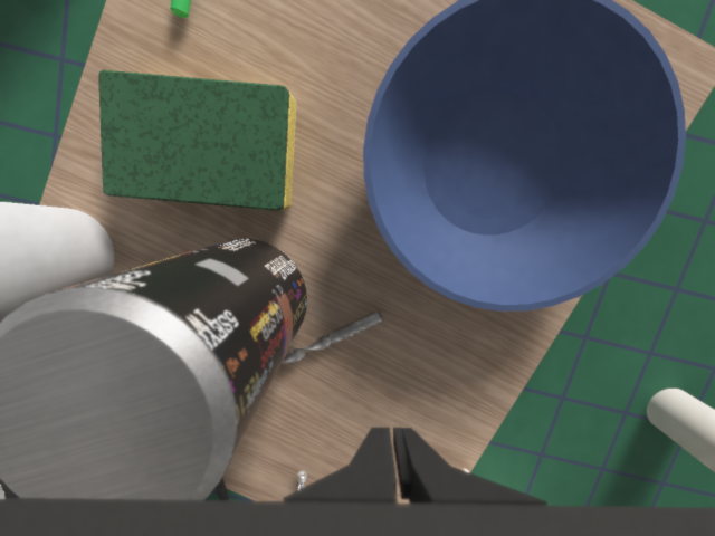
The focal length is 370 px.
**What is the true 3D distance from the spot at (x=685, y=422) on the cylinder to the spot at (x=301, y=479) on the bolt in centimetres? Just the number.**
21

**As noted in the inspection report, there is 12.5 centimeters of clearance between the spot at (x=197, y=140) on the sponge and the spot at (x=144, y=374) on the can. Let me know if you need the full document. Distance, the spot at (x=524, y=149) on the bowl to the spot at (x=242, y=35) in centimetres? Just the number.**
15.6

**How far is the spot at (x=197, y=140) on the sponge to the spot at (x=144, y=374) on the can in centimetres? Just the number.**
12.5

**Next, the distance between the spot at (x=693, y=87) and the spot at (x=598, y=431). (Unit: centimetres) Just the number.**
19.6

